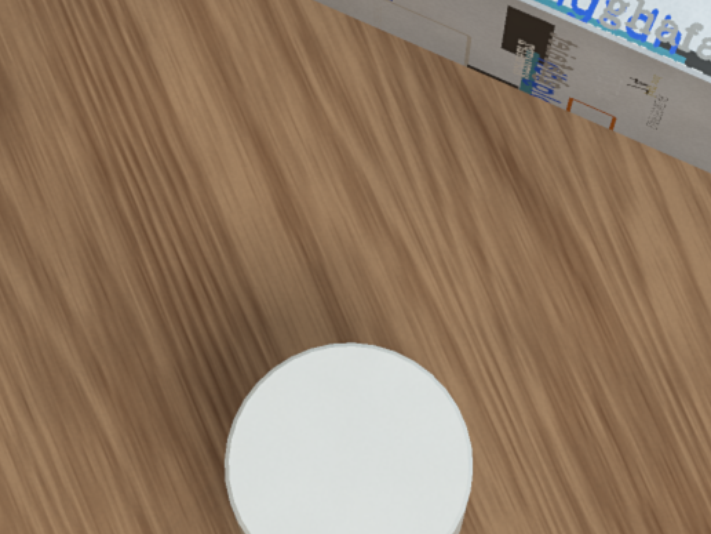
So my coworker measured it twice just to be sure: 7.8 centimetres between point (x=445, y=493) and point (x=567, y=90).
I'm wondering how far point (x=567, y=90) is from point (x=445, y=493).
7.8 centimetres
